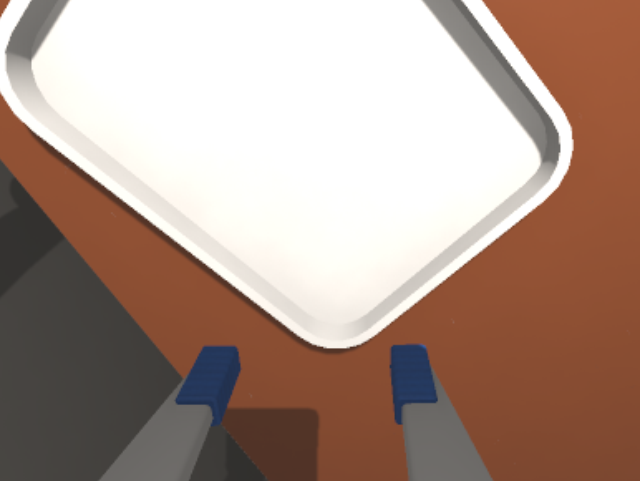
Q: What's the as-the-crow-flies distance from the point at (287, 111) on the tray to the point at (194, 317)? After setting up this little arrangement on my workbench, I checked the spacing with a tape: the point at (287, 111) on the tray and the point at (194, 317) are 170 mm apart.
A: 170 mm
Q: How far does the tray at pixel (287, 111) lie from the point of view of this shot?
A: 268 mm
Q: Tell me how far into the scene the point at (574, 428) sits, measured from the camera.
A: 361 mm
